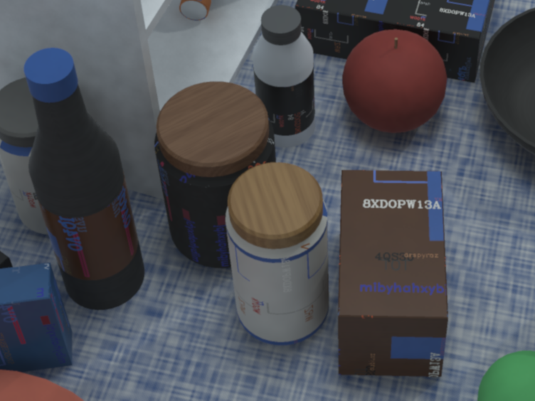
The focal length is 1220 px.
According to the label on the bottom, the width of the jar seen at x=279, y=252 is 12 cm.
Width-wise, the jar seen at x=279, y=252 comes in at 12 cm.
